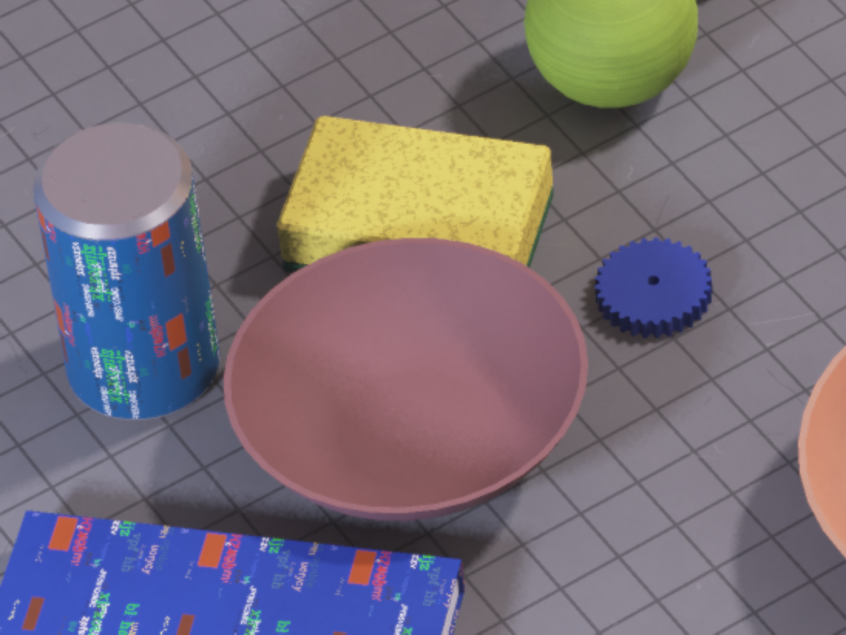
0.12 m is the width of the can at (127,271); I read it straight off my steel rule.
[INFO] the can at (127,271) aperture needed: 0.12 m.
